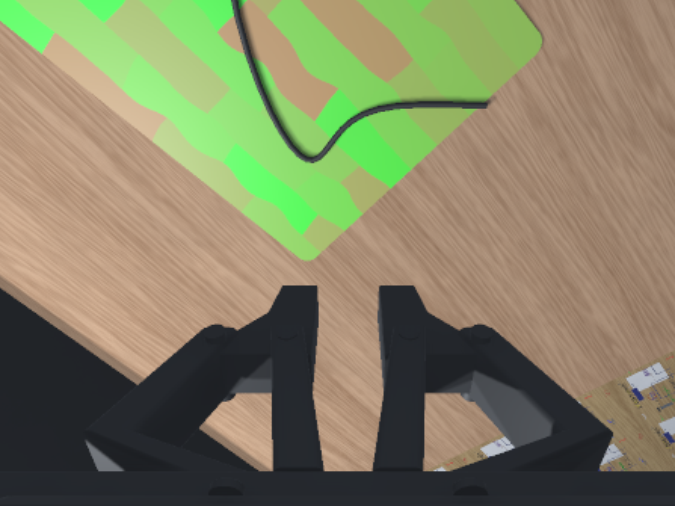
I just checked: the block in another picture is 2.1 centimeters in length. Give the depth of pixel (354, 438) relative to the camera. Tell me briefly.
Roughly 58 centimeters from the viewpoint.
